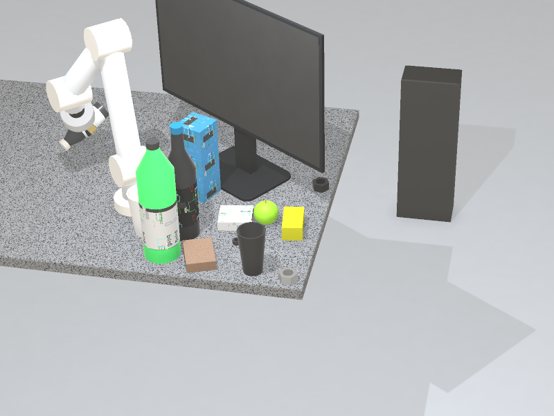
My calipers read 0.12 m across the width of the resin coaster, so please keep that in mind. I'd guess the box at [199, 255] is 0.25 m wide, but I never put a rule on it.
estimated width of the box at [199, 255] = 0.07 m.
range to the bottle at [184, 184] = 3.04 m.
